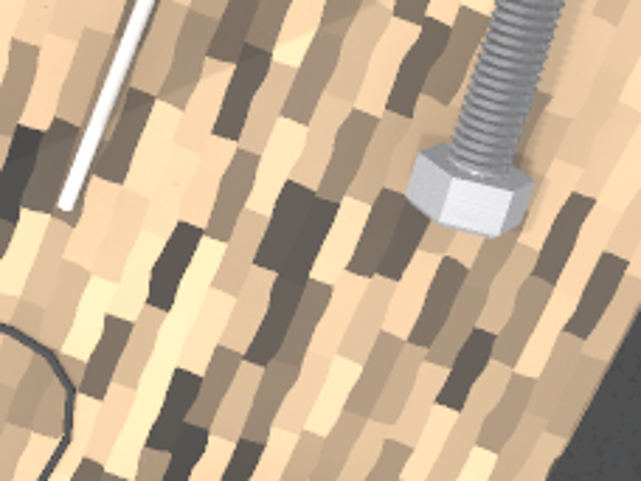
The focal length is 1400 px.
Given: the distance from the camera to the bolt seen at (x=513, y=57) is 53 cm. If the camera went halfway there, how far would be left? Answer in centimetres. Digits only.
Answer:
26.5
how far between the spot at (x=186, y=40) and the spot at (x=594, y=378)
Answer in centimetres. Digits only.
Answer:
23.2
